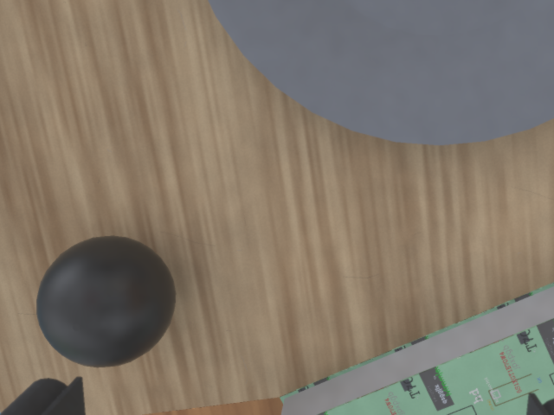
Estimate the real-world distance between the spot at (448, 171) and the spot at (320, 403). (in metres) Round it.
0.12 m

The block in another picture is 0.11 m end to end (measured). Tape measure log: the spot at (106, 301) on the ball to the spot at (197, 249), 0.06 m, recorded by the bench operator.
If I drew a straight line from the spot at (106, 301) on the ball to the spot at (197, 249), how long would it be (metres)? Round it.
0.06 m

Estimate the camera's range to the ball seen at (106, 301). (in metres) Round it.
0.22 m

